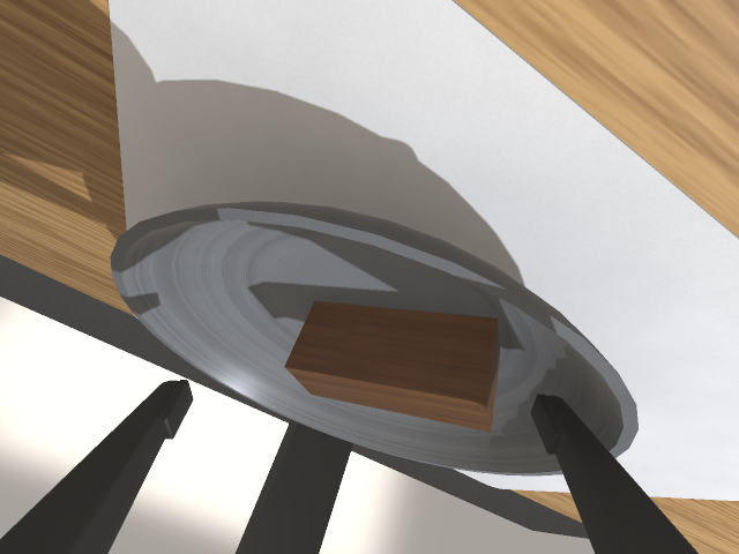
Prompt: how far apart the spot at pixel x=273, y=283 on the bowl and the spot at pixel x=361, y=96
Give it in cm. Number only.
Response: 8.6

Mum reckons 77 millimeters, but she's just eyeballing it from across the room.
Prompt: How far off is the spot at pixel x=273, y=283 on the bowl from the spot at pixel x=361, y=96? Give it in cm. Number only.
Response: 8.6

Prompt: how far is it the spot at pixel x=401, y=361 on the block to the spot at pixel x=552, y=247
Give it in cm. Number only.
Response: 5.4

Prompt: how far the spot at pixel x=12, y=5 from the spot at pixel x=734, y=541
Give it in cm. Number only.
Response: 41.7

